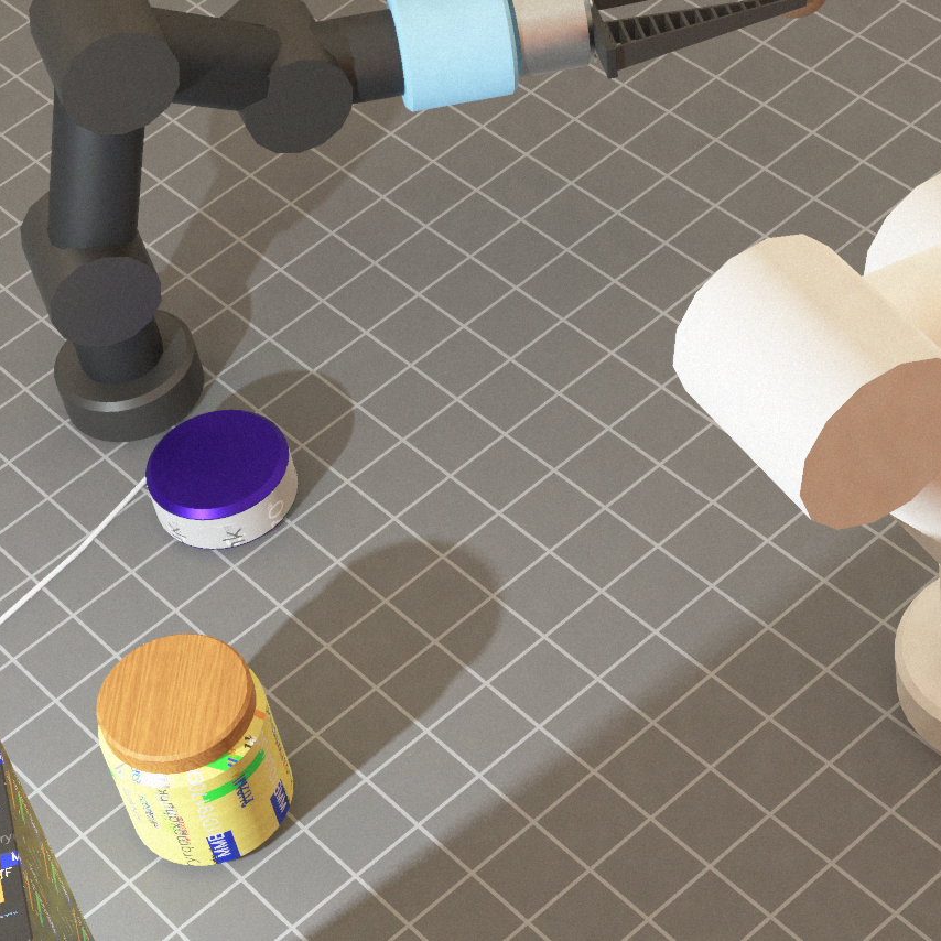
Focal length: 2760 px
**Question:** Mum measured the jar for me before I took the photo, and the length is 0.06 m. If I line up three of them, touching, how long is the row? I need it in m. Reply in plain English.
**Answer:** That would be 0.18 m.

